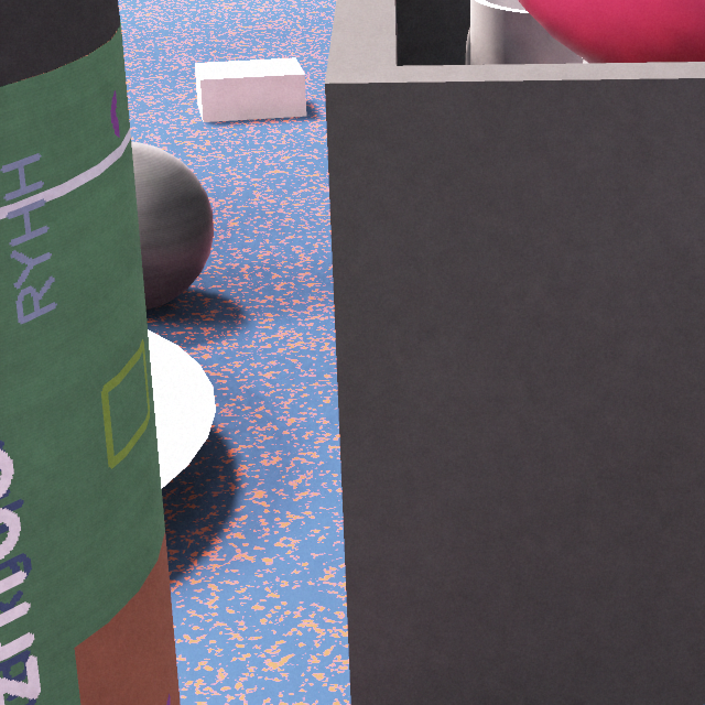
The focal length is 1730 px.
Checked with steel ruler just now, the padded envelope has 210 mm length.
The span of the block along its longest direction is 43 mm.
